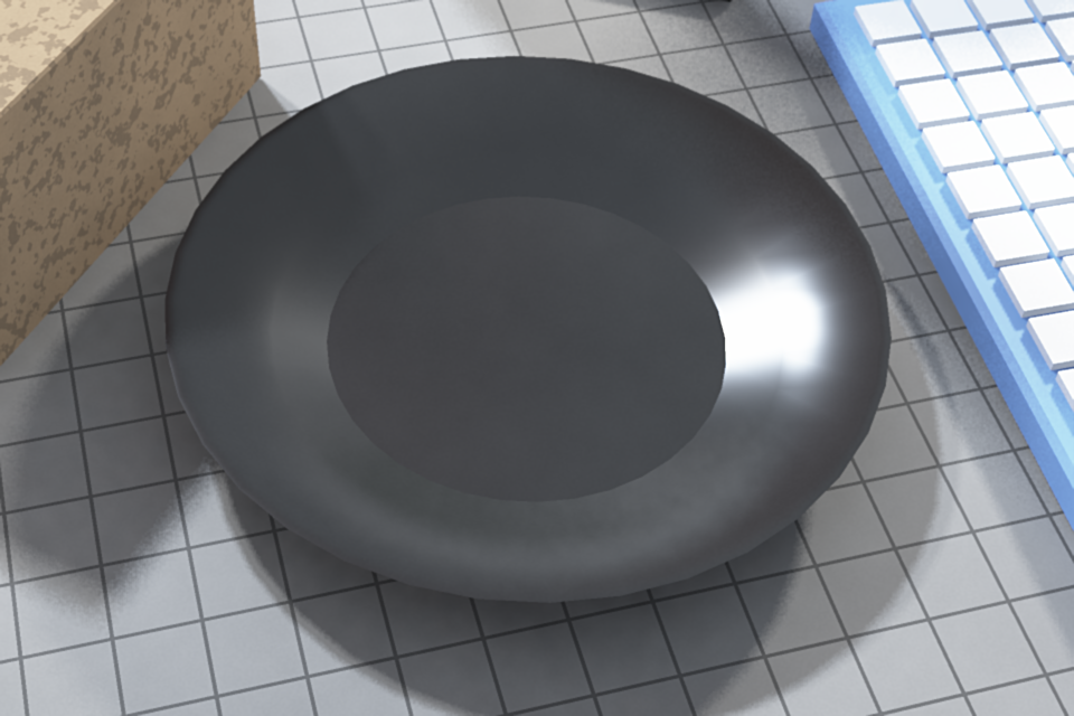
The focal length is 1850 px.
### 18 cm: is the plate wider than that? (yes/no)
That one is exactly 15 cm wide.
no

